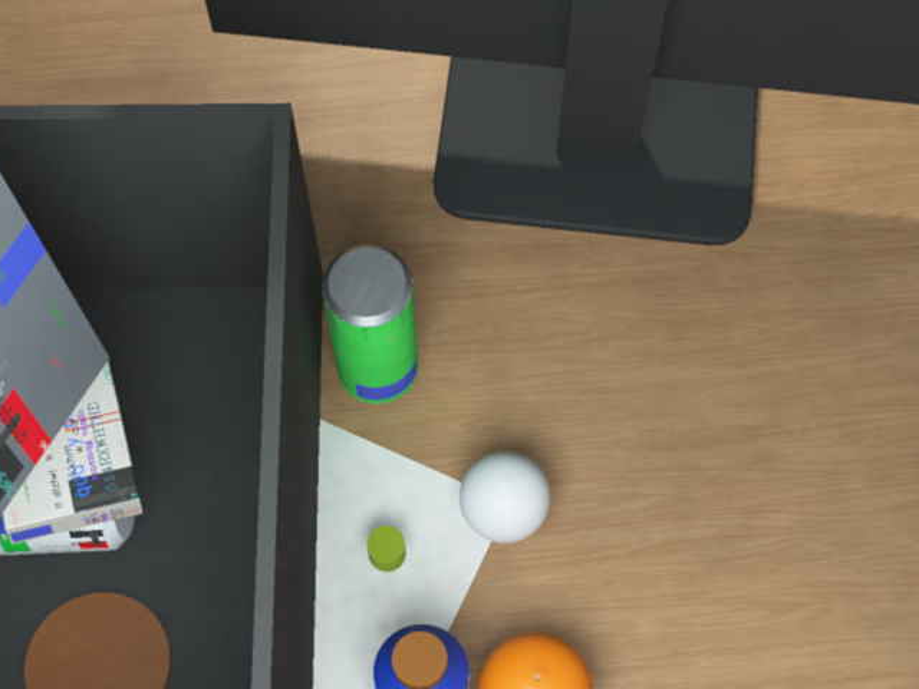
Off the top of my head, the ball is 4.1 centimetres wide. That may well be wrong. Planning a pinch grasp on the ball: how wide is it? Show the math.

Distance from the camera: about 96.2 cm
Endpoints: (460, 496), (549, 496)
Apparent size = 549 - 460 = 89 px
Focal length: about 1580 px
Actual size = distance from the camera * apparent size / focal length = 96.2 * 89 / 1580 = 5.4 cm
